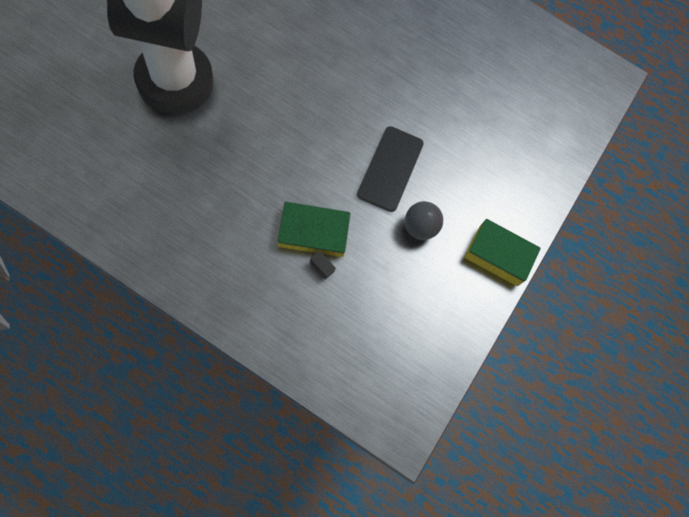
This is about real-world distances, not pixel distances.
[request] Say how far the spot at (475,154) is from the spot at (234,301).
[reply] ~51.3 centimeters.
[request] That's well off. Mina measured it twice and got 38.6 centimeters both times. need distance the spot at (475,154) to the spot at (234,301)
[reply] 38.6 centimeters.
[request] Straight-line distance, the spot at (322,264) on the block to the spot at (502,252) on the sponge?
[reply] ~23.1 centimeters.
